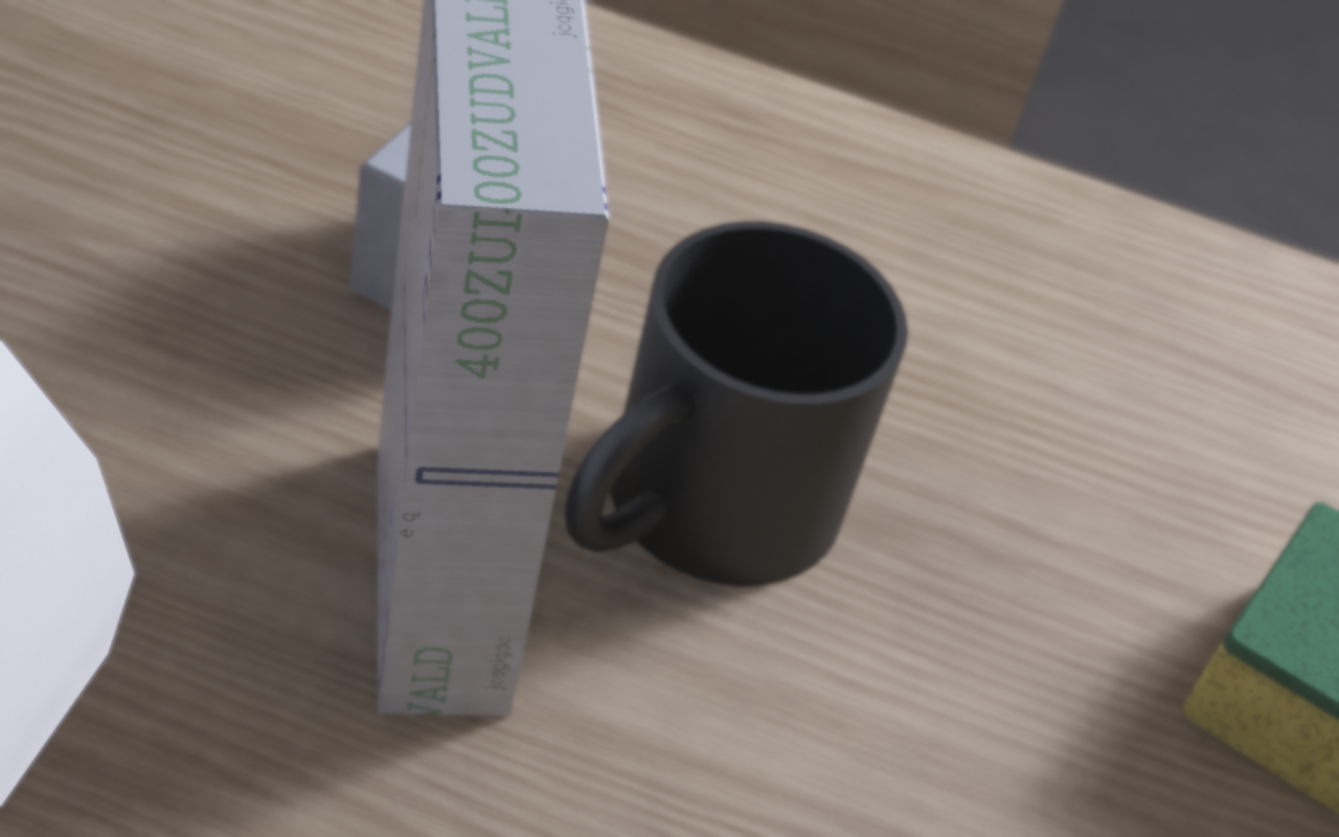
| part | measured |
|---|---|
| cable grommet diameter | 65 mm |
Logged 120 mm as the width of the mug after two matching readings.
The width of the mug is 120 mm.
